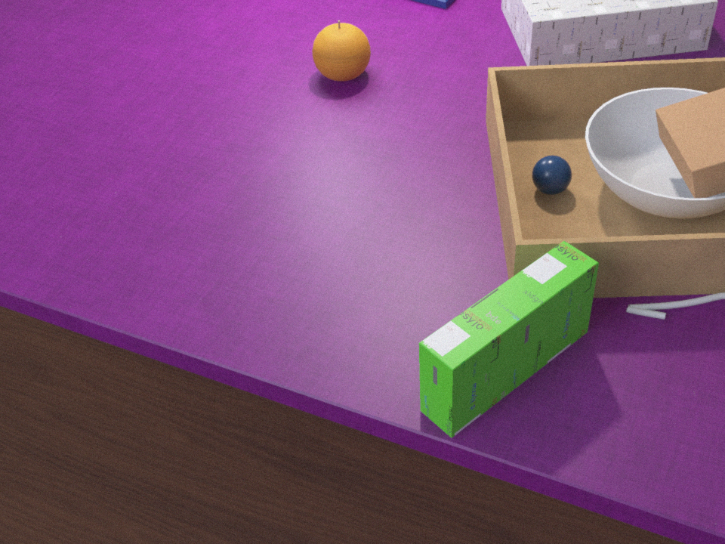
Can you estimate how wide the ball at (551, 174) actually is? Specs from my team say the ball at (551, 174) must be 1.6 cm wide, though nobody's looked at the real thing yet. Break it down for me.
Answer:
Depth ~ 101.5 cm
Opposite edges: (532, 175), (571, 175)
Apparent size = 571 - 532 = 39 px
Focal length ~ 950 px
Actual size = depth * apparent size / focal length = 101.5 * 39 / 950 = 4.2 cm
